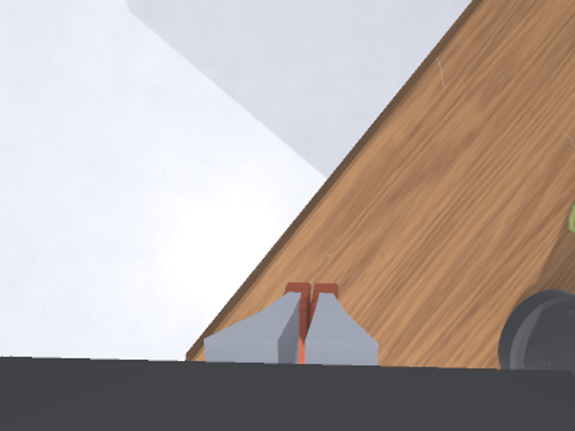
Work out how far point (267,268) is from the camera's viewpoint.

35.3 centimeters

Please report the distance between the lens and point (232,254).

100.1 centimeters

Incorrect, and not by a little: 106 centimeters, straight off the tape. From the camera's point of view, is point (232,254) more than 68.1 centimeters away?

yes

